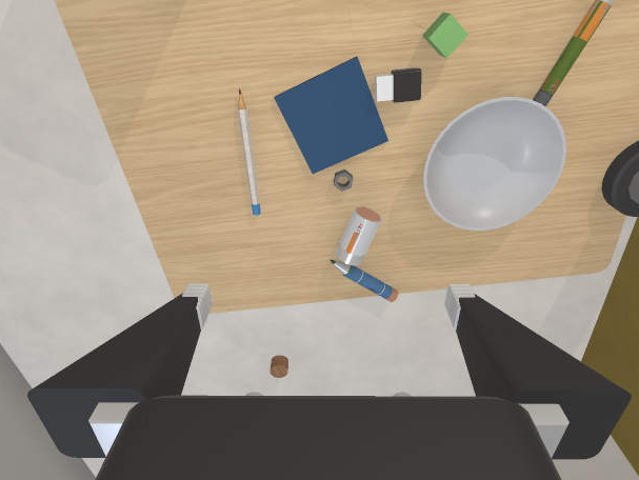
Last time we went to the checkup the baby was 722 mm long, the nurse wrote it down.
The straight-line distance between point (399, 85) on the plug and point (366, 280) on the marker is 229 mm.
